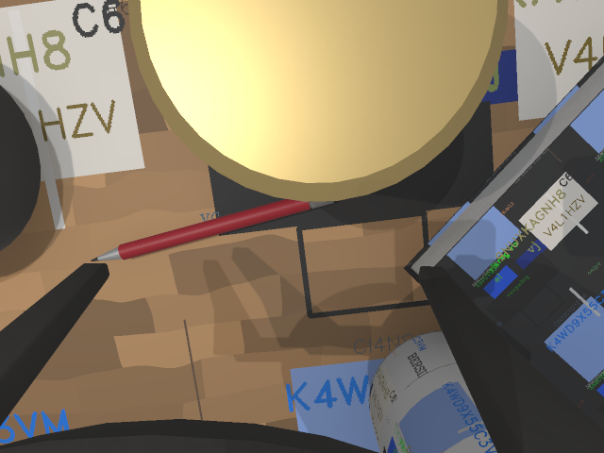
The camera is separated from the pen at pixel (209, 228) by 7 inches.
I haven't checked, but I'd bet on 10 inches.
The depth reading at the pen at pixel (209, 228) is 7 inches.
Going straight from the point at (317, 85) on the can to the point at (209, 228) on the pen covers 5 inches.
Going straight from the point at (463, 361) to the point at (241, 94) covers 3 inches.
